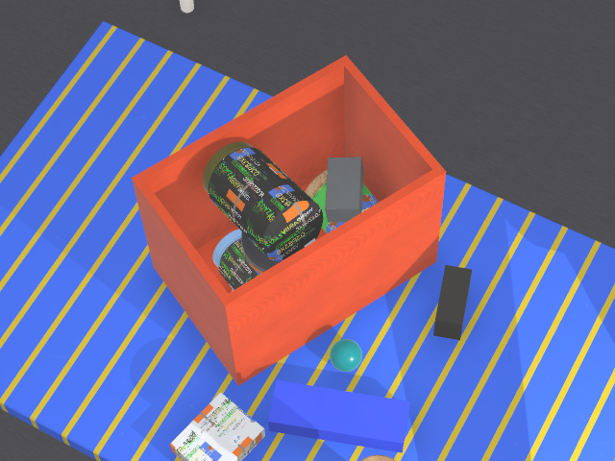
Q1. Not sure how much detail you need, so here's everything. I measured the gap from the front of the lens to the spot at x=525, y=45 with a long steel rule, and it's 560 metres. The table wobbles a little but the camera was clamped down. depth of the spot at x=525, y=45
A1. That 560 metres doesn't fit this picture. I'd estimate 2.97 metres.

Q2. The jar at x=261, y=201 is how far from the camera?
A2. About 1.67 metres

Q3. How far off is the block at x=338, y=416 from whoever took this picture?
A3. About 1.76 metres

